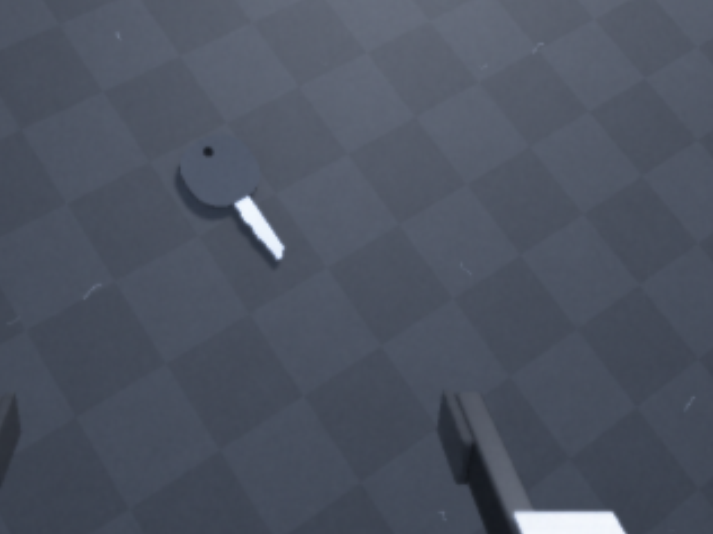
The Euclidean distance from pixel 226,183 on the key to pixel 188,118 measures 1.2 inches.
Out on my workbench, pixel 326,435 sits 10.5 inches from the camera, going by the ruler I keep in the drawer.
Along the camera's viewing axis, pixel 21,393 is 9.6 inches out.
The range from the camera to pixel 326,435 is 10.5 inches.
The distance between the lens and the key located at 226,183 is 11.2 inches.
